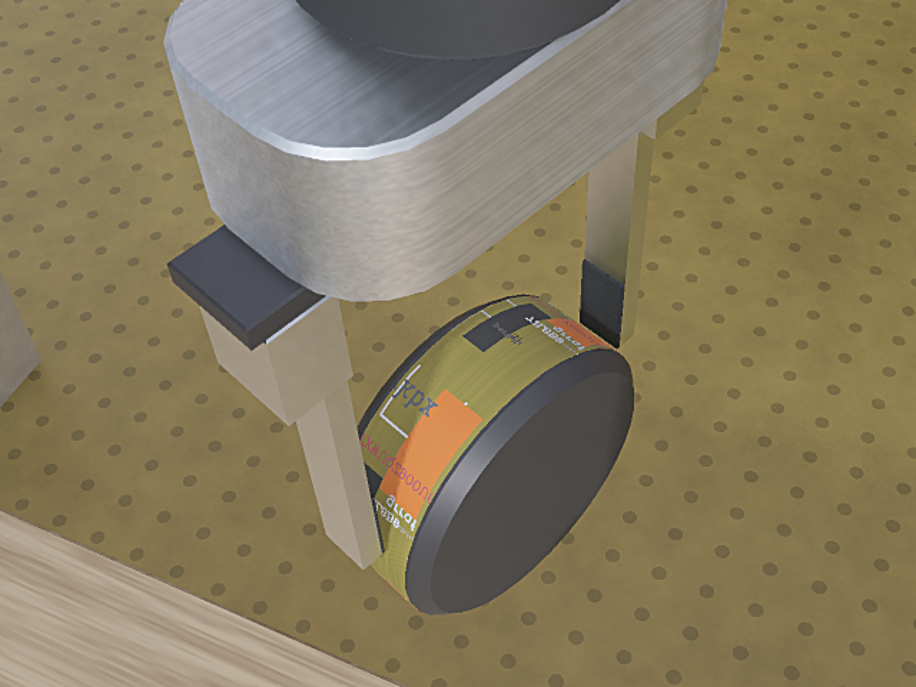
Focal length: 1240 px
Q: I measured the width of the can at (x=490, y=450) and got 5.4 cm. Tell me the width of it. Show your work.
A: Actual size = 5.4 cm (from the question)
No estimate is needed, so the answer is 5.4 cm.
